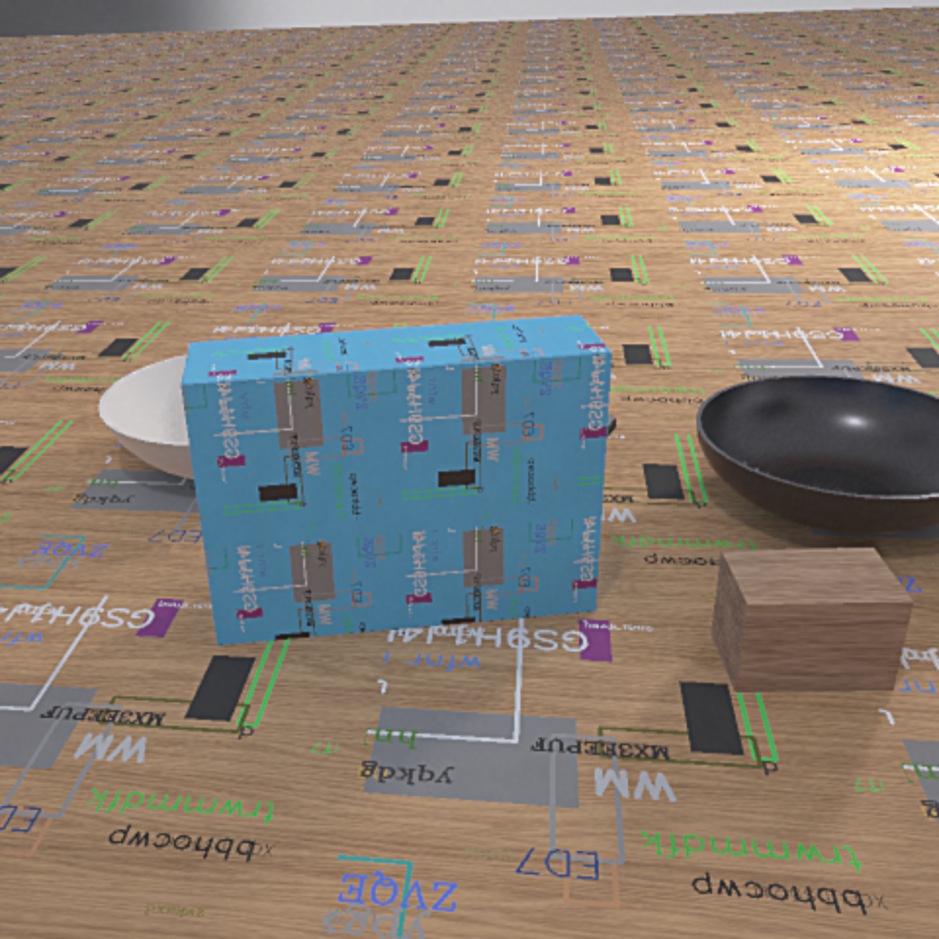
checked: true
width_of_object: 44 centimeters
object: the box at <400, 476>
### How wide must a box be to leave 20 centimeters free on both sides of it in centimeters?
It works out to 84 centimeters.

